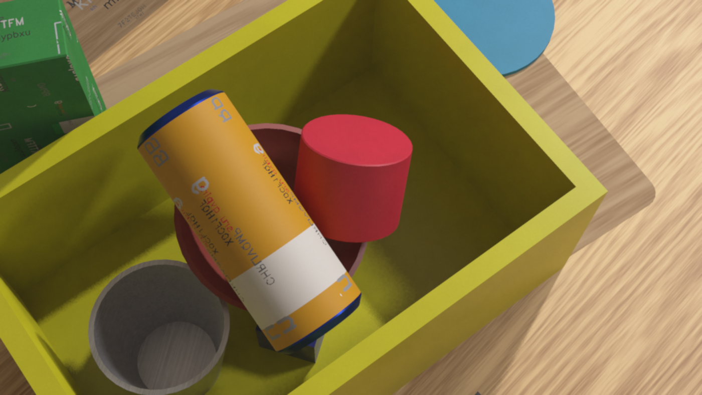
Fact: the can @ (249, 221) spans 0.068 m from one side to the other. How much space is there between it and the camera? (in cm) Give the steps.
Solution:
Actual size = 6.8 cm (given)
Endpoints: (206, 250), (292, 191)
Apparent size = sqrt((292 - 206)^2 + (250 - 191)^2) = 104 px
Focal length: about 1060 px
Depth = focal length * actual size / apparent size = 1060 * 6.8 / 104 = 69.3 cm
